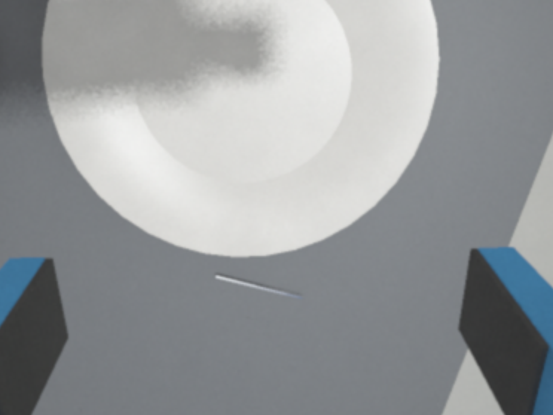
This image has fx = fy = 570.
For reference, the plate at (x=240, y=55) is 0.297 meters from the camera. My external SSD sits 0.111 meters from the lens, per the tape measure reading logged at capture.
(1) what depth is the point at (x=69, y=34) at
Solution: 0.281 meters
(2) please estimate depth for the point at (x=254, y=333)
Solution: 0.374 meters
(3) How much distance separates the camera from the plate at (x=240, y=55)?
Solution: 0.297 meters
